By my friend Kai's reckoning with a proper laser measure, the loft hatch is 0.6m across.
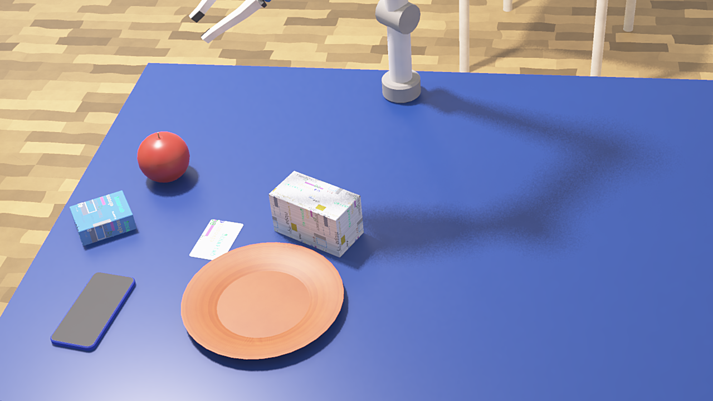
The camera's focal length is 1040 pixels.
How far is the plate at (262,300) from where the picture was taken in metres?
1.5m
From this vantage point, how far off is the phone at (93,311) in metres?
1.5m
